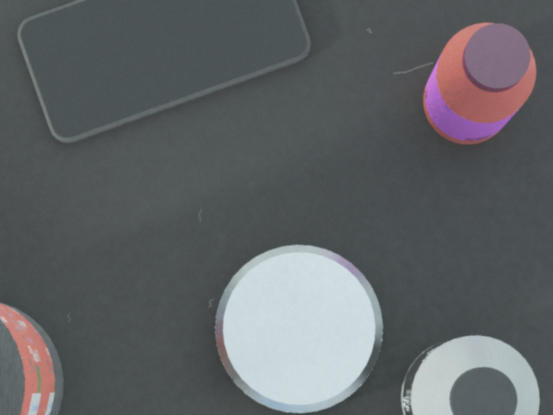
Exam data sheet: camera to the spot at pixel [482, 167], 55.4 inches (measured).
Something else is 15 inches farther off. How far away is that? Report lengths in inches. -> 70.4 inches
